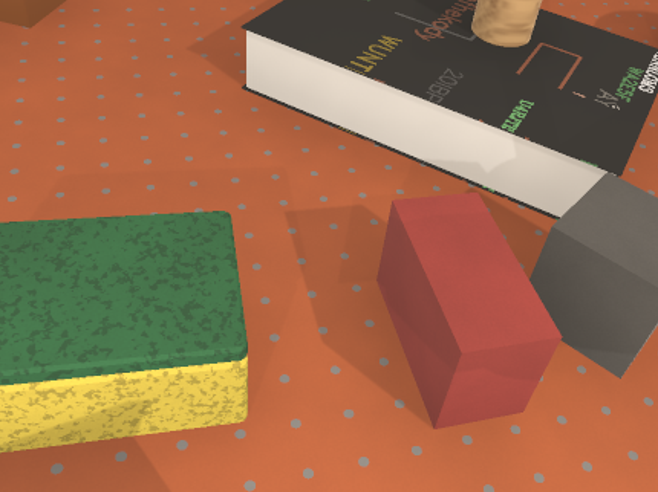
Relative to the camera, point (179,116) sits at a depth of 32.9 cm.
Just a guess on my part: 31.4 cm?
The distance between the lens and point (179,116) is 32.9 cm.
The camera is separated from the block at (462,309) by 20.3 cm.
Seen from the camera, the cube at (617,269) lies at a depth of 21.8 cm.
